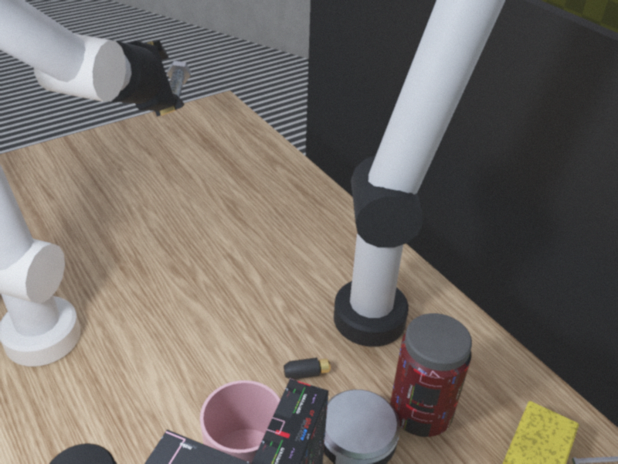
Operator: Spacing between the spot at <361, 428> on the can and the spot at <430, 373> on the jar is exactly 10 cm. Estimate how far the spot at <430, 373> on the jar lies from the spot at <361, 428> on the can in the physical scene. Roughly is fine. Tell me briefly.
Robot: From what you told me, 10 cm.
